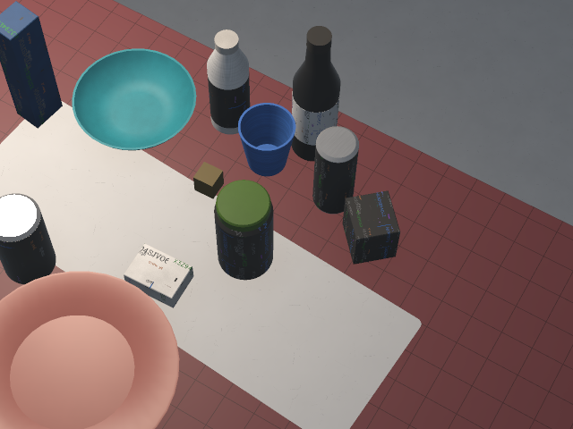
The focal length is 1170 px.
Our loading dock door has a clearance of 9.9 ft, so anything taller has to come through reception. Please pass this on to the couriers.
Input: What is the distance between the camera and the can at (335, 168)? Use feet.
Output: 4.7 ft
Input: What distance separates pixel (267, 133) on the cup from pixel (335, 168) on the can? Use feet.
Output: 0.5 ft
